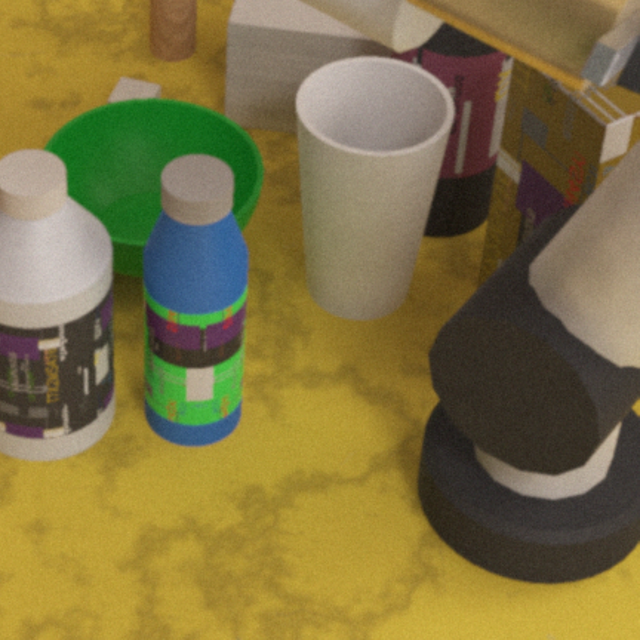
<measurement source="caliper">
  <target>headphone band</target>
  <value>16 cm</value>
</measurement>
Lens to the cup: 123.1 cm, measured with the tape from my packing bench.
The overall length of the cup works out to 17.5 cm.
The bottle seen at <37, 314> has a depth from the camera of 114.6 cm.
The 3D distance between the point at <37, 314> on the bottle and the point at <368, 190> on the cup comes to 23.1 cm.
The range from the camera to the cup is 123.1 cm.
